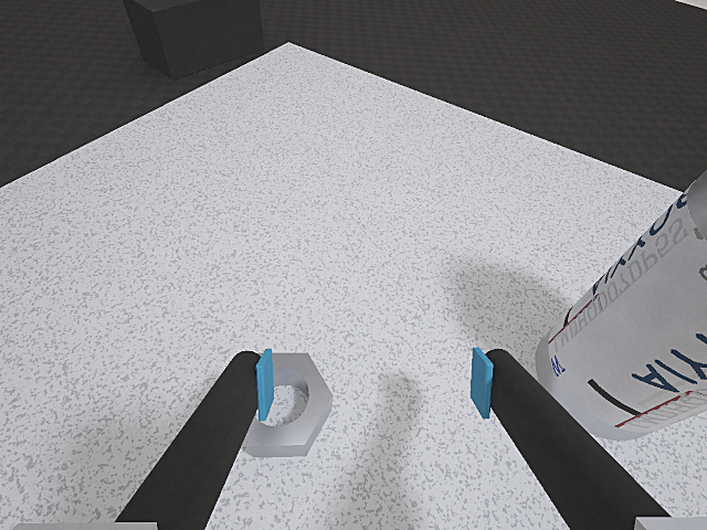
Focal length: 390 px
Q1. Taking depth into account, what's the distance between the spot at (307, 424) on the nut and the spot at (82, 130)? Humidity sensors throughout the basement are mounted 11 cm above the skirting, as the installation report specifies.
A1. Approx. 189.6 cm

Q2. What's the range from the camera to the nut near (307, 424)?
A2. Approx. 15.4 cm

